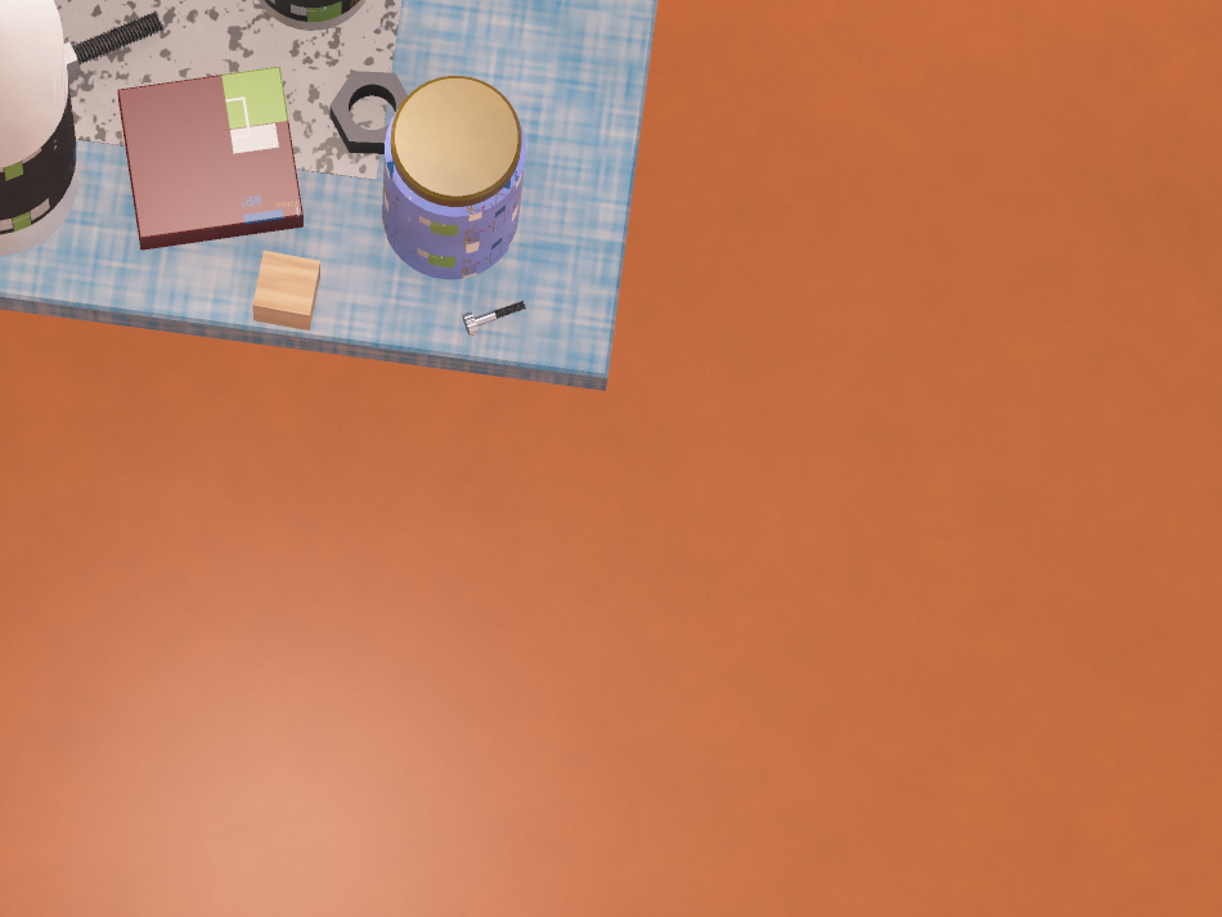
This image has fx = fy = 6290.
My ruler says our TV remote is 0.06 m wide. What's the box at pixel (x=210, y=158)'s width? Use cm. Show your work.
Distance ≈ 326.2 cm
Edges: (129, 169), (292, 146)
Span in pixels = √((292 - 129)² + (169 - 146)²) = 165 px
True span = distance × span in pixels / focal length = 326.2 × 165 / 6290 = 8.6 cm
